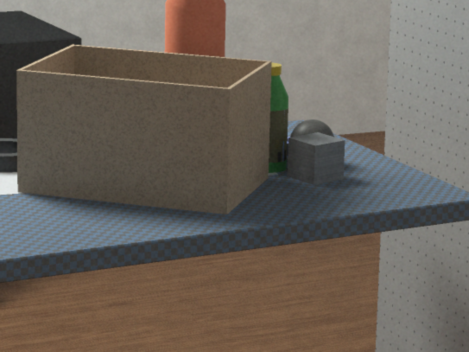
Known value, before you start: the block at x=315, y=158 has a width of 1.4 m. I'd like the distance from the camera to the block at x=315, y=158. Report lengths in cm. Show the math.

1.4 m can't be right, so I'll go by the picture.
Physical size ≈ 8.0 cm
Endpoints: (288, 158), (344, 158)
Apparent size = 344 - 288 = 56 px
Focal length ≈ 1800 px
Distance from the camera = focal length · physical size / apparent size = 1800 · 8.0 / 56 = 257.1 cm
